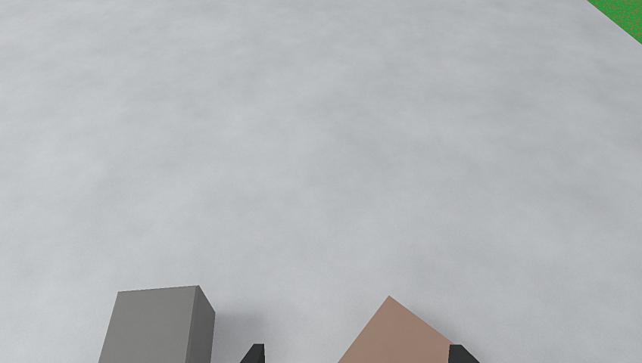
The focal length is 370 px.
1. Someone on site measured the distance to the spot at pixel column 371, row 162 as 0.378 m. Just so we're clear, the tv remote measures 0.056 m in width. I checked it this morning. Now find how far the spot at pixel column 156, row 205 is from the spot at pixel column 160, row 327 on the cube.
0.15 m
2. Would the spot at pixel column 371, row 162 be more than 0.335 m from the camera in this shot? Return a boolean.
true
